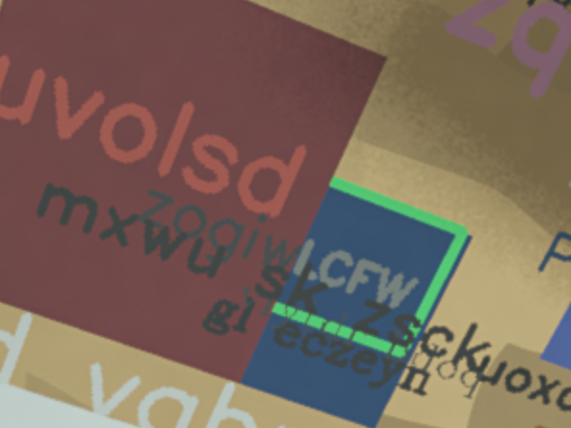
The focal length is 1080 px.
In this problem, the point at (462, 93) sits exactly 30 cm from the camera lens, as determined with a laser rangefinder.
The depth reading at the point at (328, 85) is 29 cm.
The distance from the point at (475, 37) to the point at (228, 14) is 7 cm.
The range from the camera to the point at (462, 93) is 30 cm.
